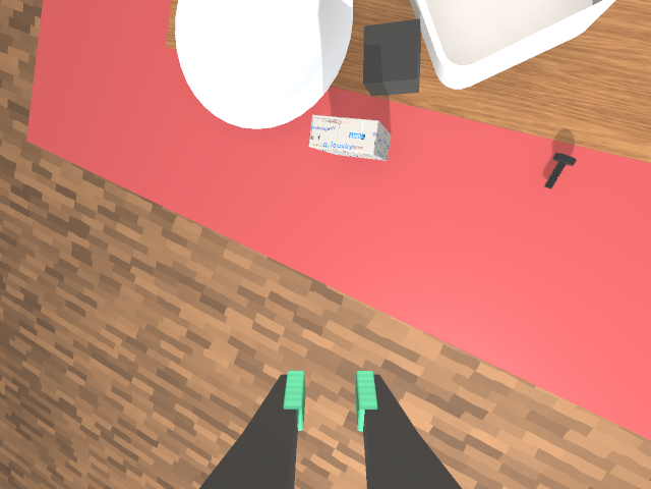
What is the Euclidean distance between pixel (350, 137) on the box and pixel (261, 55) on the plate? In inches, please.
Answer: 7.7
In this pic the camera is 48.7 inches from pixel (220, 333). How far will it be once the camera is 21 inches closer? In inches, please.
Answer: 27.7
